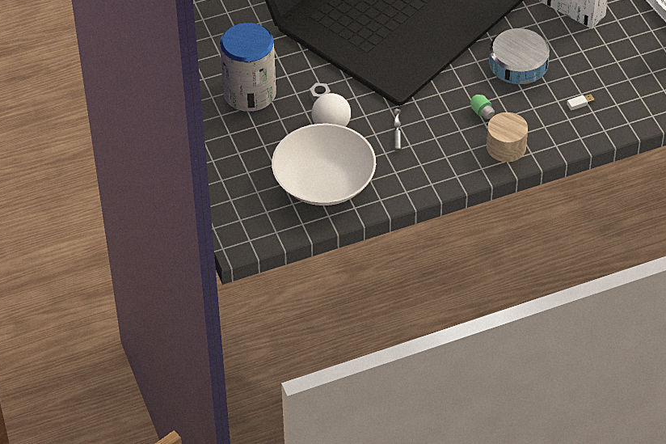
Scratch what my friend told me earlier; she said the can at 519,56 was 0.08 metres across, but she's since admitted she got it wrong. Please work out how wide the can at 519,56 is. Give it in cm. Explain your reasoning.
Depth ≈ 298.7 cm
Edge pixels: (490, 53), (548, 59)
Size in the image = √((548 − 490)² + (59 − 53)²) = 58 px
Focal length ≈ 2110 px
Real size = depth × size in the image ÷ focal length = 298.7 × 58 ÷ 2110 = 8.2 cm
